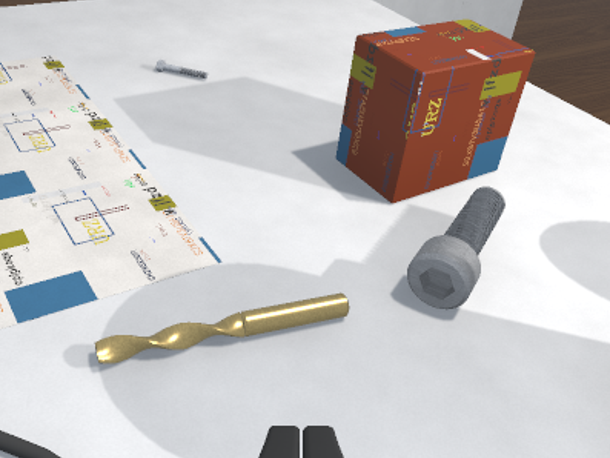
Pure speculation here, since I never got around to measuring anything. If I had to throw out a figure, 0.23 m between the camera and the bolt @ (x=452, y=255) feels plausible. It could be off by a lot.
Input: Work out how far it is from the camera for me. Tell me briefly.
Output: Roughly 0.254 m.
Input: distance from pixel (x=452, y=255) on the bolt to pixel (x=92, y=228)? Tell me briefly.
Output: Roughly 0.142 m in a straight line.
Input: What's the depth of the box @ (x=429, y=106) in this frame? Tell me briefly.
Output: Depth: 0.297 m.
